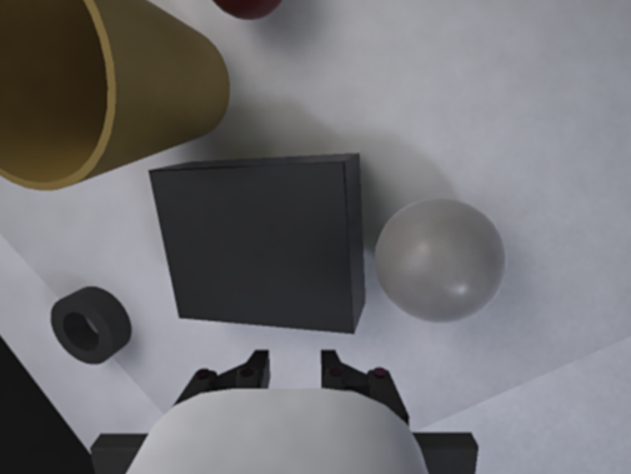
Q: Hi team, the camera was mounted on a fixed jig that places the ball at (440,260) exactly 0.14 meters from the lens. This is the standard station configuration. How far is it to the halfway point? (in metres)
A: 0.07 meters
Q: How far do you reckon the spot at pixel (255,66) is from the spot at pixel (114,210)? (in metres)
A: 0.13 meters
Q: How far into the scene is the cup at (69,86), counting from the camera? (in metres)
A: 0.17 meters
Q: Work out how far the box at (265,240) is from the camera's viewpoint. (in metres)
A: 0.18 meters
